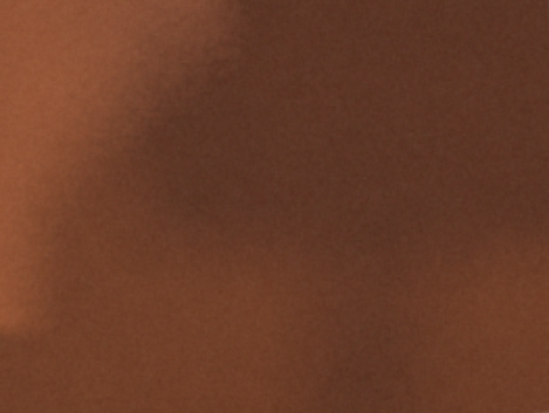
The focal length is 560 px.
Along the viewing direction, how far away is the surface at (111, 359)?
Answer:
9.7 cm.
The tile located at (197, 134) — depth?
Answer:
7.5 cm.
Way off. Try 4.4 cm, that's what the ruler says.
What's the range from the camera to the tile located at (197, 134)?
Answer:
4.4 cm.
